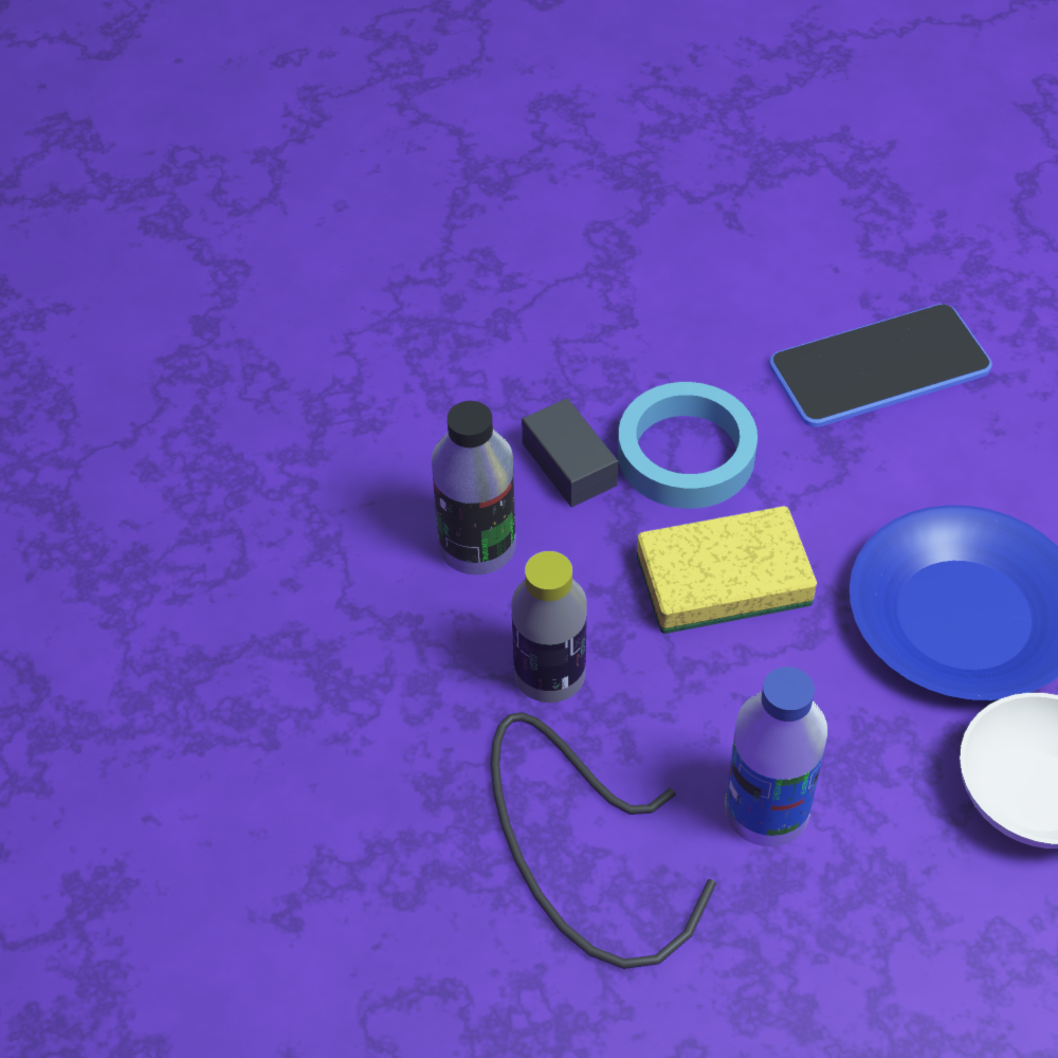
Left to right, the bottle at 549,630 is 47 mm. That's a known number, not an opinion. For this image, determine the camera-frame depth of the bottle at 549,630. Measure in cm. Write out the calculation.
Physical size ≈ 4.7 cm (from the question)
Edges: (512, 626), (585, 626)
Apparent size = 585 − 512 = 73 px
Focal length ≈ 1870 px
Distance from the camera = focal length × physical size ÷ apparent size = 1870 × 4.7 ÷ 73 = 120.4 cm
